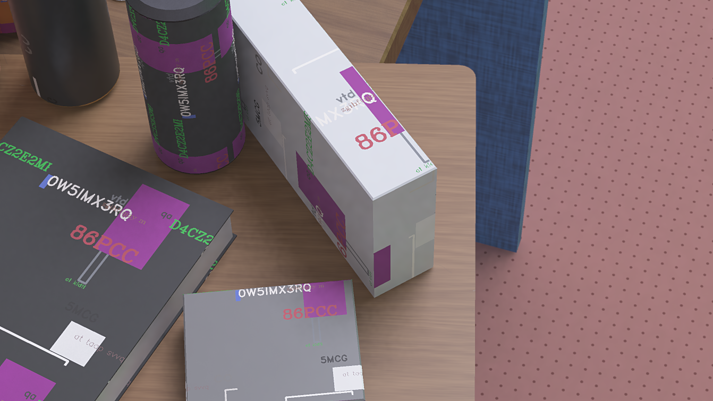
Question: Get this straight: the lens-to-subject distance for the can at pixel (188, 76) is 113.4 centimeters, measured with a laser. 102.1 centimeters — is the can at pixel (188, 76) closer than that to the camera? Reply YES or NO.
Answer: NO

